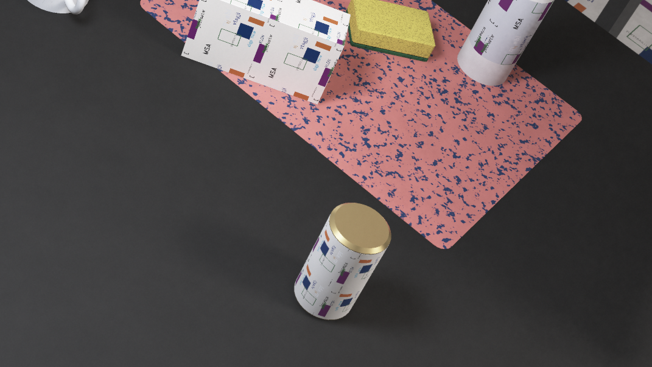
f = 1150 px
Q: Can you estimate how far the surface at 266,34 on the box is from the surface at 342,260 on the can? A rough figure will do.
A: About 35 cm.
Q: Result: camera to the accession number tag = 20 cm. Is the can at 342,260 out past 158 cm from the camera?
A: No.
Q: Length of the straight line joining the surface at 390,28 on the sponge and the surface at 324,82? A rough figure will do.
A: About 18 cm.
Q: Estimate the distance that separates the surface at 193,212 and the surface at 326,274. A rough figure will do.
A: About 18 cm.
